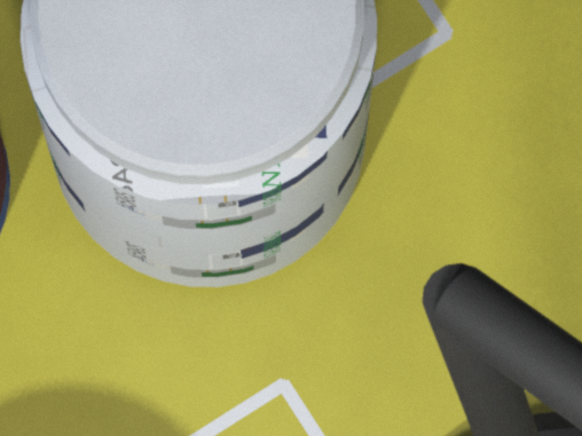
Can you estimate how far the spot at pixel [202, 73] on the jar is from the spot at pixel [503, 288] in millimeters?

226

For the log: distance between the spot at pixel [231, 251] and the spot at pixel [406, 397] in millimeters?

77

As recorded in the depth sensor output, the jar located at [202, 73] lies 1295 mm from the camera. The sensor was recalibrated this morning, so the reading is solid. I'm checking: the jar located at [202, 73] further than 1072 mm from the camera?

Yes.

